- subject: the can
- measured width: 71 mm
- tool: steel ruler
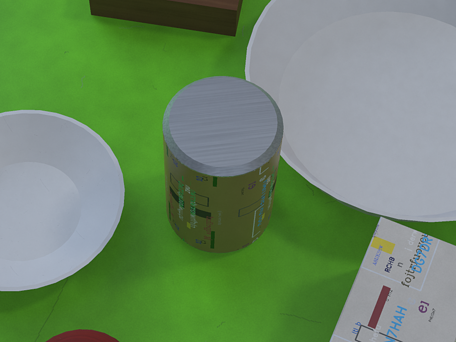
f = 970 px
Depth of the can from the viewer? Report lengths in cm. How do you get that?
Real size ≈ 7.1 cm, as given
Opposite edges: (164, 164), (278, 164)
Apparent size = 278 − 164 = 114 px
Depth = focal length × real size ÷ apparent size = 970 × 7.1 ÷ 114 = 60.4 cm
